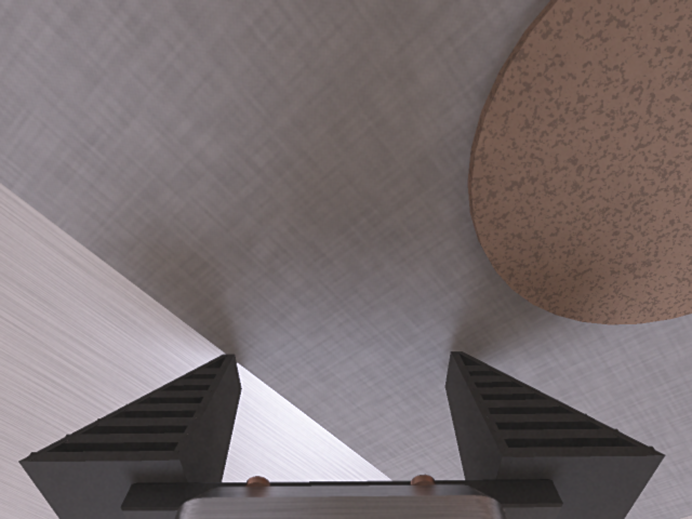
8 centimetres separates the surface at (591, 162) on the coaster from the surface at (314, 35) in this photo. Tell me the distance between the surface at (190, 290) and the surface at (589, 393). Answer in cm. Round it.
16
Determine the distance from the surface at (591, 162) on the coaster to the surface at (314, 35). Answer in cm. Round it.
8
